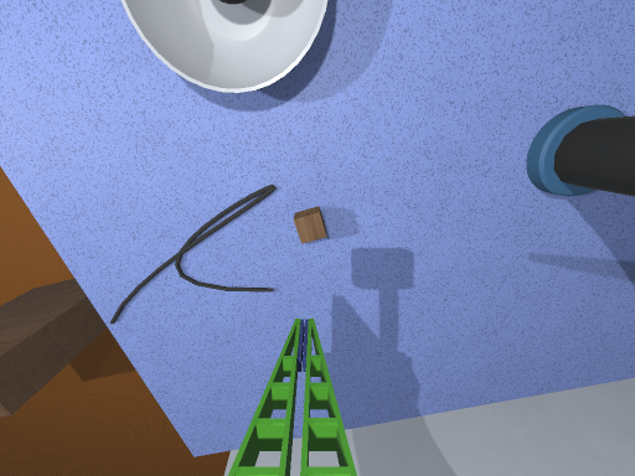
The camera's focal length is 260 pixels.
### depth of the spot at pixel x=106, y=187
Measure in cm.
28.9 centimetres

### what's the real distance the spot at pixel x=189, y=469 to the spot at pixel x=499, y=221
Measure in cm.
270 centimetres

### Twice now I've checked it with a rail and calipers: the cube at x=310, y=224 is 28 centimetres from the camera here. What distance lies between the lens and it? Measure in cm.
28 centimetres

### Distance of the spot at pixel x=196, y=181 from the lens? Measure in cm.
29.1 centimetres

